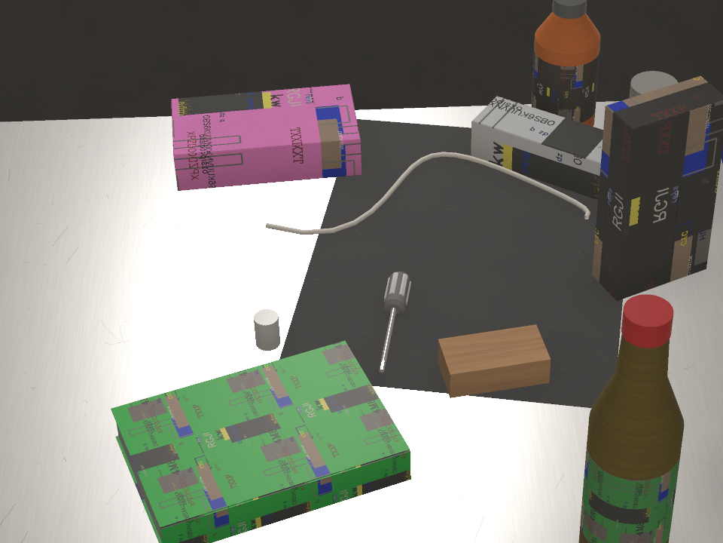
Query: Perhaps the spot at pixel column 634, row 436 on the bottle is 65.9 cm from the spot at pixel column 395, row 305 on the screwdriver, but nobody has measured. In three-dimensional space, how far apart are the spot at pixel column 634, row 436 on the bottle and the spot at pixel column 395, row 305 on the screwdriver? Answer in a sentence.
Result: My estimate is 34.9 cm.
